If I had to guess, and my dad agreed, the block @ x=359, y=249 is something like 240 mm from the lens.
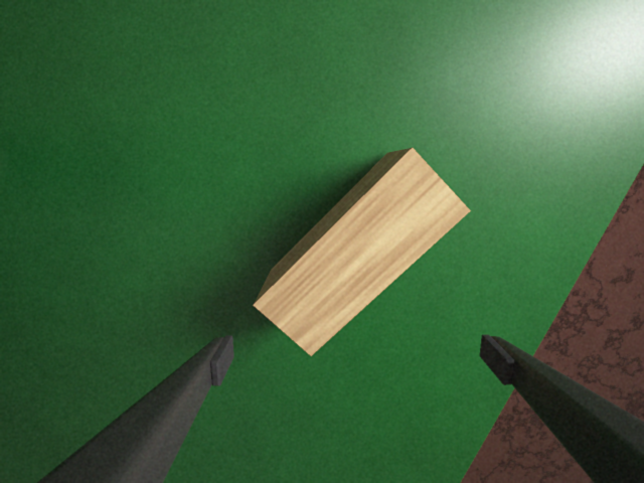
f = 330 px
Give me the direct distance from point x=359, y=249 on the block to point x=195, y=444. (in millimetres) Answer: around 236 mm
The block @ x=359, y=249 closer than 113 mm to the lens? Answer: no
